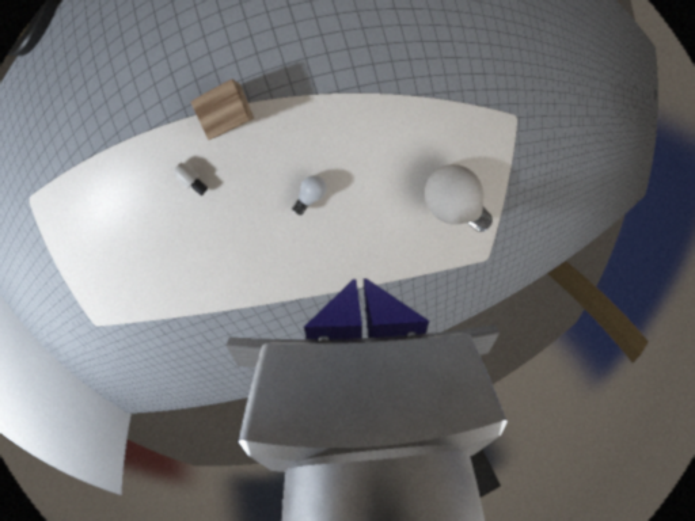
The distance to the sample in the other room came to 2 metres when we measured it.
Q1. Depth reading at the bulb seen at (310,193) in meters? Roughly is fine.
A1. I'd estimate 0.19 metres.

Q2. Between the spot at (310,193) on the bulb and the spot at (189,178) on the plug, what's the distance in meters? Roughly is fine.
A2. That's roughly 0.1 metres.

